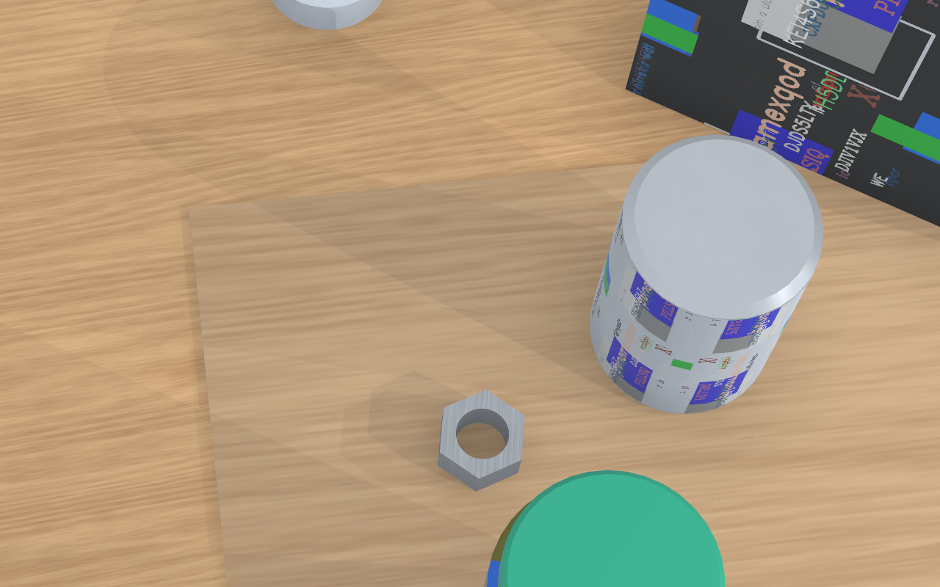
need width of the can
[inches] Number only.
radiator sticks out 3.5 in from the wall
2.8
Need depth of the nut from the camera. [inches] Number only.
33.8
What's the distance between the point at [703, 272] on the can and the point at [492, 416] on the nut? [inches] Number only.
4.8
